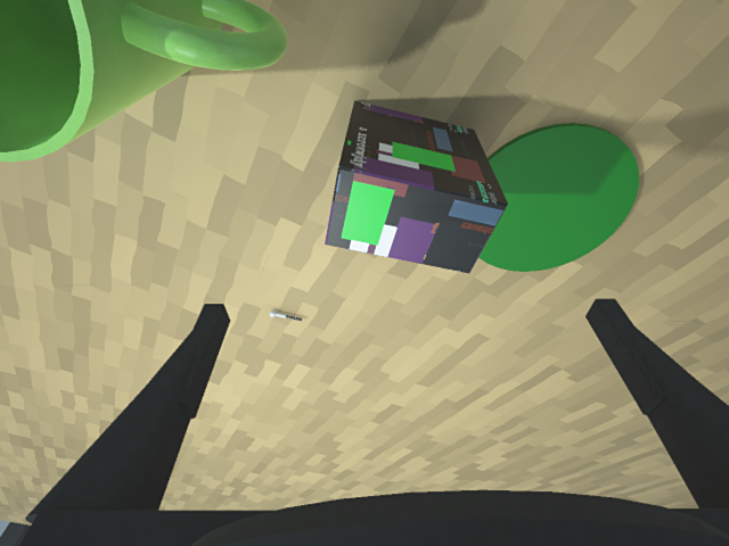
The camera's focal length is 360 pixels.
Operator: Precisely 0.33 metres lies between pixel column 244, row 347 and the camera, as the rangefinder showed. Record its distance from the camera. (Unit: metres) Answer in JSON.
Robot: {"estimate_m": 0.33}
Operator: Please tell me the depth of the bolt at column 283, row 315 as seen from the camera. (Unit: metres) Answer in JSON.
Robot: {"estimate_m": 0.292}
